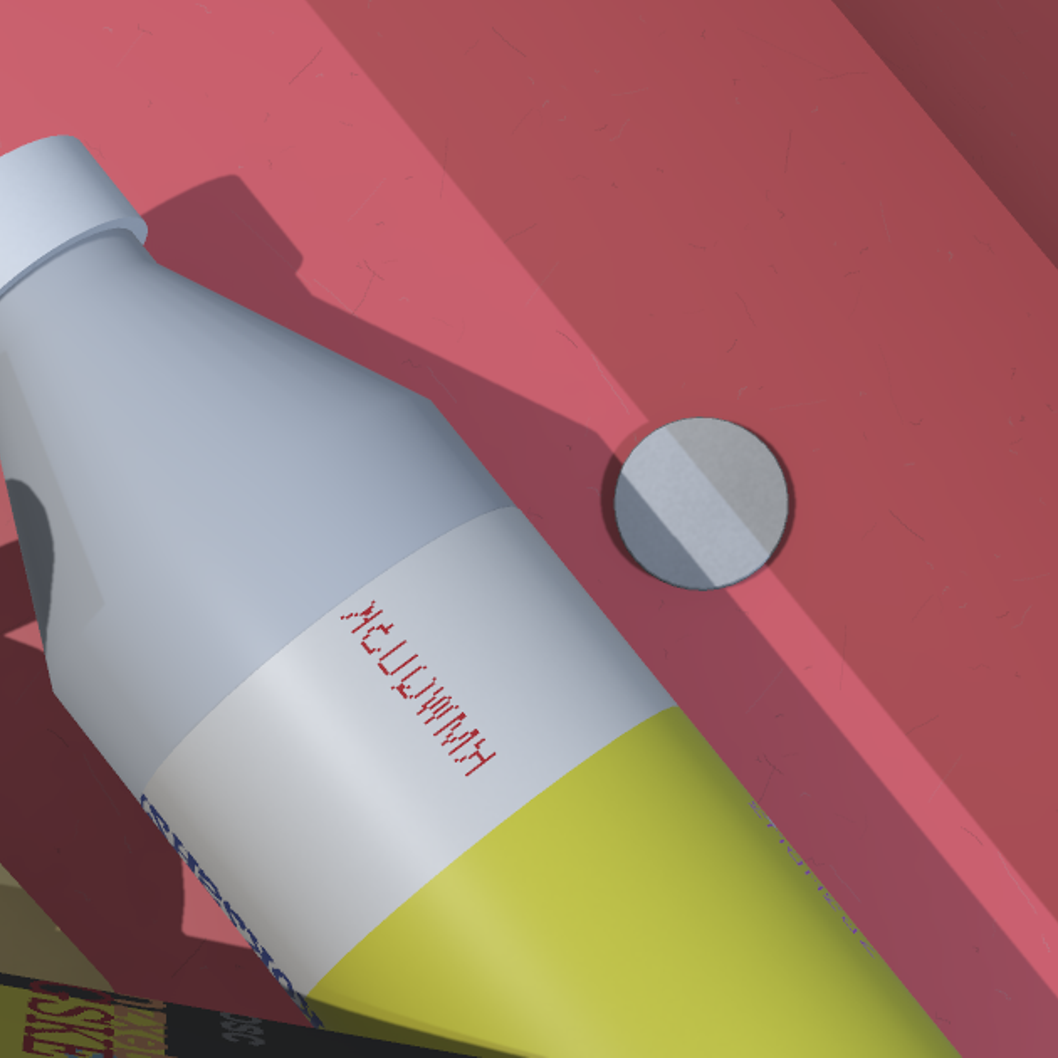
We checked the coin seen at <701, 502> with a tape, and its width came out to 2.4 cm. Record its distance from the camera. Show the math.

Physical span = 2.4 cm (your figure)
Edge pixels: (615, 503), (788, 503)
Span in the image = 788 − 615 = 173 px
Focal length ≈ 3440 px
Depth = focal length × physical span ÷ span in the image = 3440 × 2.4 ÷ 173 = 47.7 cm
